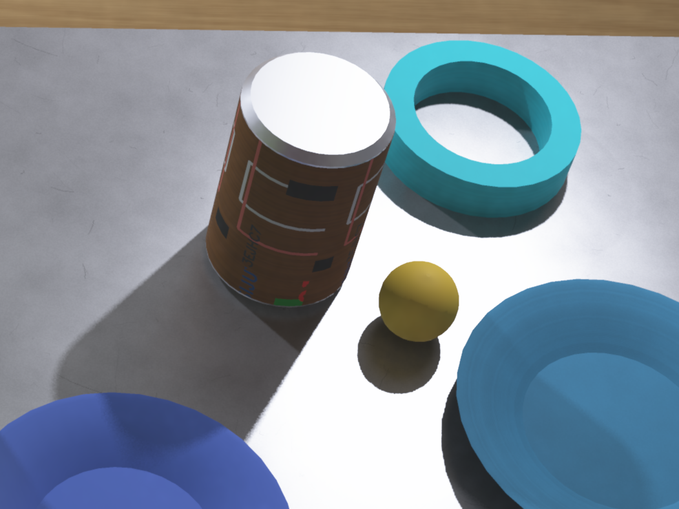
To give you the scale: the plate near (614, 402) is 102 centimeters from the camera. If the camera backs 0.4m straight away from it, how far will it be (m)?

1.42m.

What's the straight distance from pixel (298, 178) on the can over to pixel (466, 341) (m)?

0.136m.

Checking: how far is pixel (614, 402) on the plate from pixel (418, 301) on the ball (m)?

0.108m.

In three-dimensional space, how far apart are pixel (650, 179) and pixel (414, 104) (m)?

0.131m.

